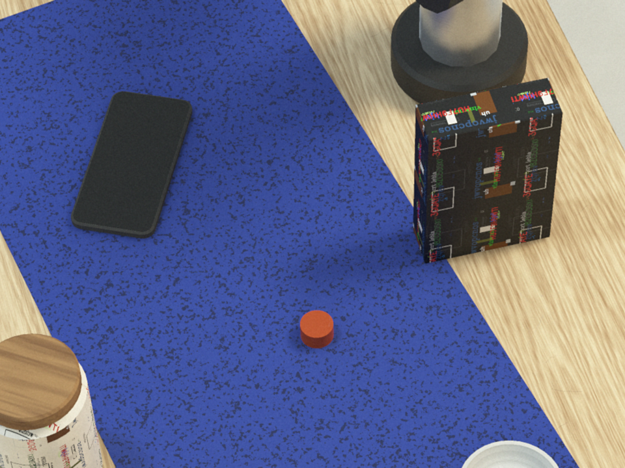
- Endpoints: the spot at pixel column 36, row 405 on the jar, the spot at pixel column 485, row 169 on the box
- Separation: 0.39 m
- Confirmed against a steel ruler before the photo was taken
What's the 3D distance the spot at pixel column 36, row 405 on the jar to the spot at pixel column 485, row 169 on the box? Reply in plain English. Straight line: 0.39 m.
